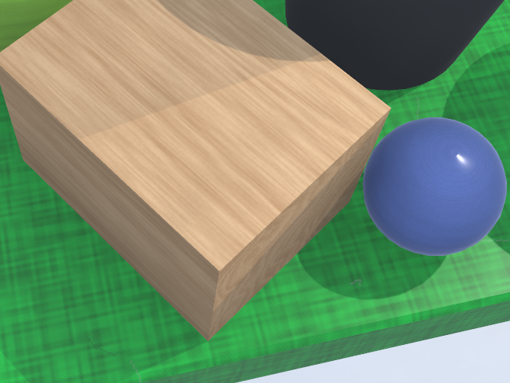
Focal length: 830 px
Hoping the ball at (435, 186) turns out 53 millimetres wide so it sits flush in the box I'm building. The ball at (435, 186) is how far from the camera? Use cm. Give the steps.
Real size ≈ 3.8 cm
Opposite edges: (363, 186), (506, 186)
Size in pixels = 506 − 363 = 143 px
Distance = focal length × real size / size in pixels = 830 × 3.8 / 143 = 22.1 cm
